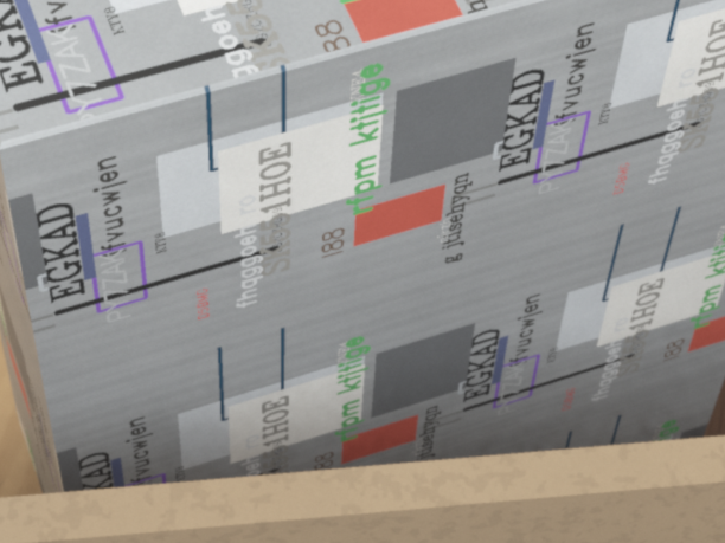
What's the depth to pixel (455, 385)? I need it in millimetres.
435 millimeters

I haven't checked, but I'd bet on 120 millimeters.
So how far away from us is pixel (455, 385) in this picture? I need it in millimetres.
435 millimeters

